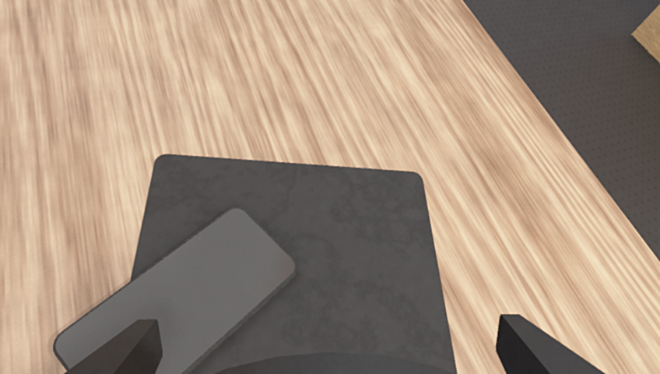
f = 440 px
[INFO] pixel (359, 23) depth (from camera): 47.9 centimeters
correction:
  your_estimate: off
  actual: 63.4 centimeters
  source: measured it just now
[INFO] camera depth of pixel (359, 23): 63.4 centimeters
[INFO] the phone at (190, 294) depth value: 37.9 centimeters
